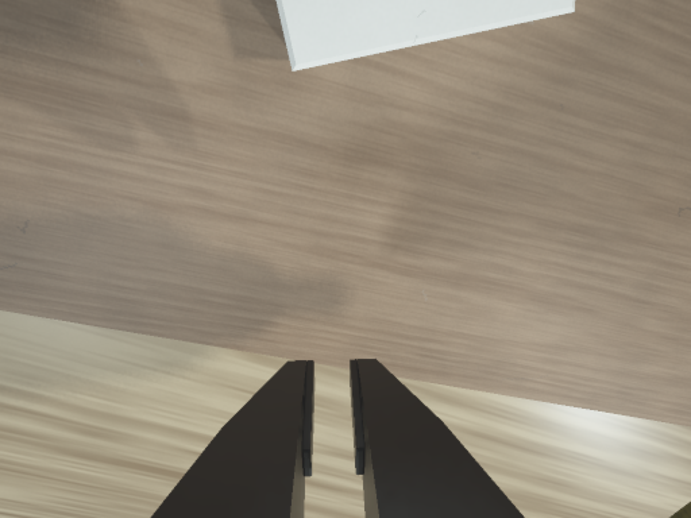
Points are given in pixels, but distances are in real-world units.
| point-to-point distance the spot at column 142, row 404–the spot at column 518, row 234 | 15 centimetres. |
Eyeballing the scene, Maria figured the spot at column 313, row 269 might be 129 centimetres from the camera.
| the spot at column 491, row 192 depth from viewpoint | 13 centimetres. |
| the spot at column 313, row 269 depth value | 14 centimetres. |
